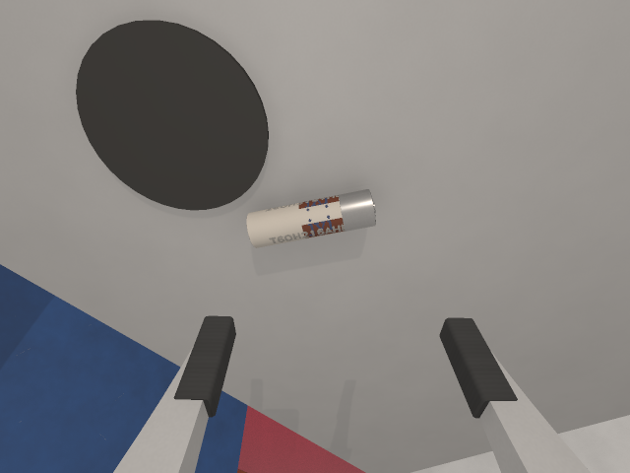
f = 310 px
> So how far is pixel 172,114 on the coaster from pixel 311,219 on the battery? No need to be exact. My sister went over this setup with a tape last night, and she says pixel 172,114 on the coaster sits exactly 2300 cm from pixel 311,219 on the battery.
I think there's been a mix-up: it looks like 8 cm, not 2300 cm.
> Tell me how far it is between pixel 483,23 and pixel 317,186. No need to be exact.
10 cm
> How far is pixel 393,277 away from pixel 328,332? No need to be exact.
Just about 7 cm.
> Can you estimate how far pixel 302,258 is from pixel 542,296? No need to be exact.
Estimated: 18 cm.
